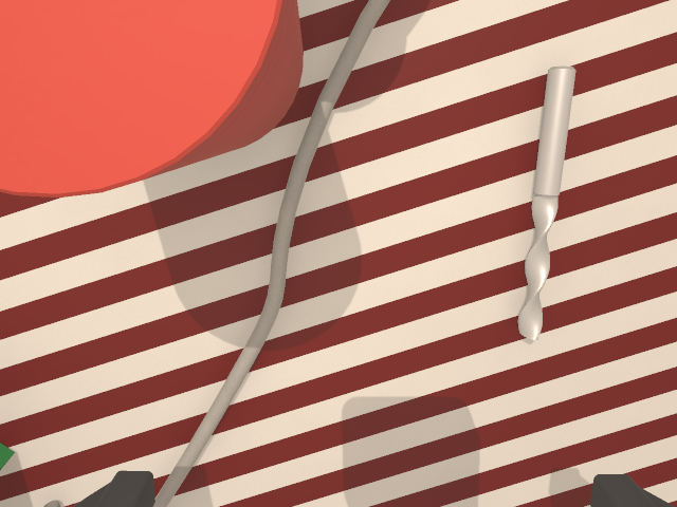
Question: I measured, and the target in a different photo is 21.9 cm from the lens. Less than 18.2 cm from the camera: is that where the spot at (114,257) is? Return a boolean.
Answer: true

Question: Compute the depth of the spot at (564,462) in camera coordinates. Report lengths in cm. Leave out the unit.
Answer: 16

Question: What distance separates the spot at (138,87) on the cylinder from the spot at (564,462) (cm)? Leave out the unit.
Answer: 16.1

